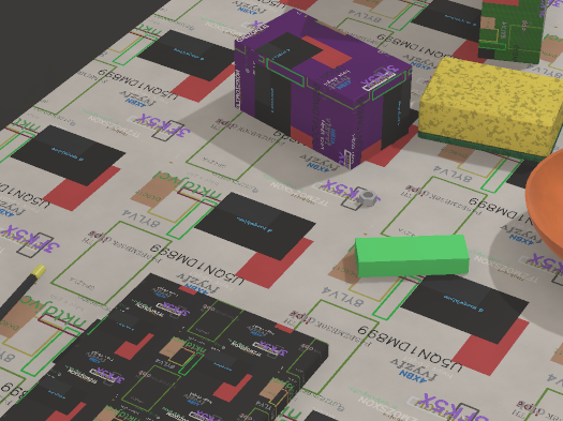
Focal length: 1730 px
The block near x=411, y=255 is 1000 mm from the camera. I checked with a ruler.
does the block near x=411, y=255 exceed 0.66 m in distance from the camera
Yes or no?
yes

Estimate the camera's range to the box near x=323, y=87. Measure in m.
Depth: 1.07 m.

